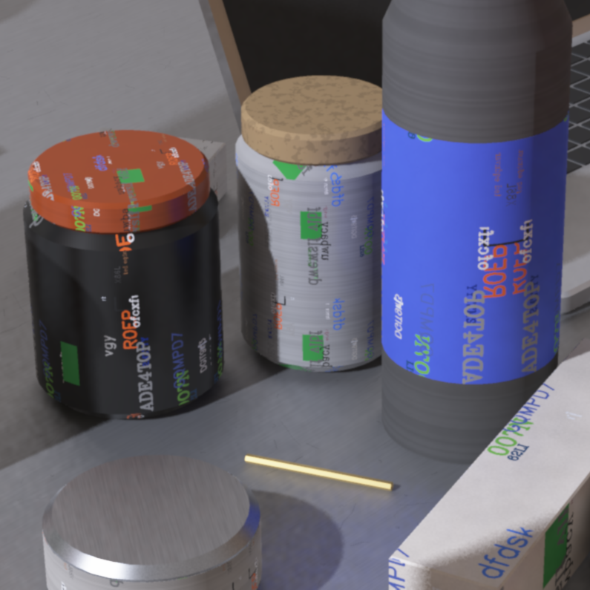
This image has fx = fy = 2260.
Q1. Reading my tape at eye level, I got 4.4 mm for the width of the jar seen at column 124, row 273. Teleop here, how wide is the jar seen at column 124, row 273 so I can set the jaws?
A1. About 84 mm, going by the photo. Is 4.4 mm a typo?

